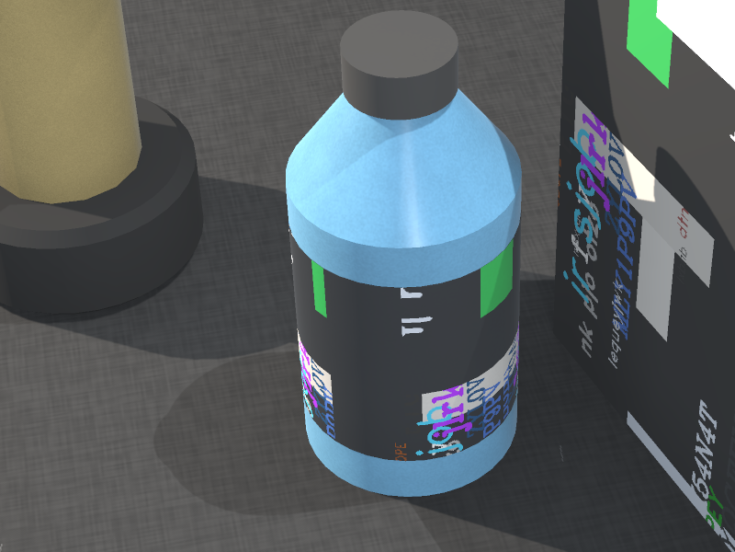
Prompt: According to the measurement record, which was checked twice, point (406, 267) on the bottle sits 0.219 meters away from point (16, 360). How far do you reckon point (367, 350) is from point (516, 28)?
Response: 0.331 meters

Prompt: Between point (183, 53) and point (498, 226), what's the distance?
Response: 0.343 meters

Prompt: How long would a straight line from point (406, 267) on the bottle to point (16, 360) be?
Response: 0.219 meters

